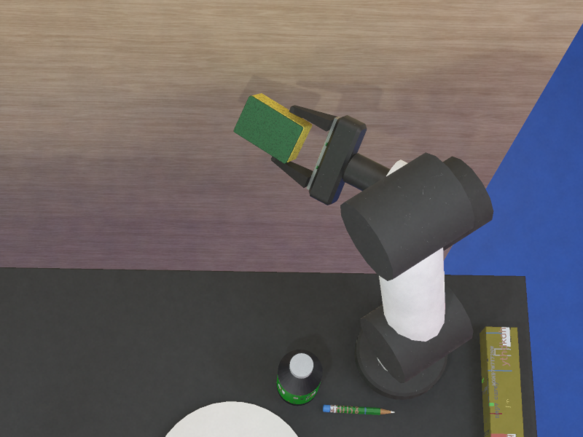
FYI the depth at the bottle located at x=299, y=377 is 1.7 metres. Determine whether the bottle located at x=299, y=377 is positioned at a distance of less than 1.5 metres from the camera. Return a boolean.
False

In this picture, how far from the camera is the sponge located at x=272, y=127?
1.75 metres

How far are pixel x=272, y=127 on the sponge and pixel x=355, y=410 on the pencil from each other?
0.54 metres

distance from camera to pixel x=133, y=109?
2 metres

